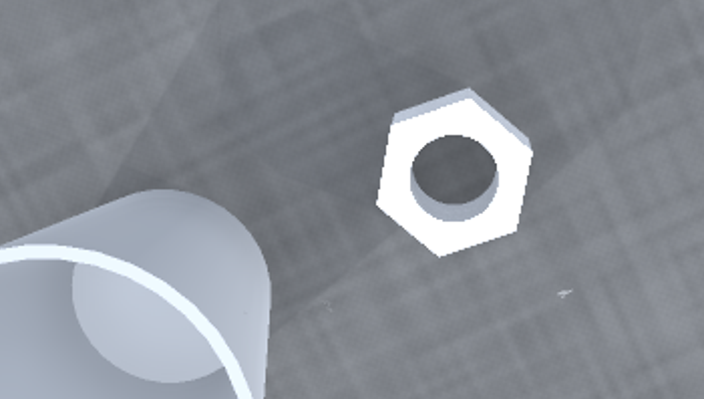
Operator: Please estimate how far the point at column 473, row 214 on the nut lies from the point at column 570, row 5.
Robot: About 0.064 metres
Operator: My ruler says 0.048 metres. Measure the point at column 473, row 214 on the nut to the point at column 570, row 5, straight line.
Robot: 0.048 metres
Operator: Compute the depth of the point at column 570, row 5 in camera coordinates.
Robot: About 0.264 metres
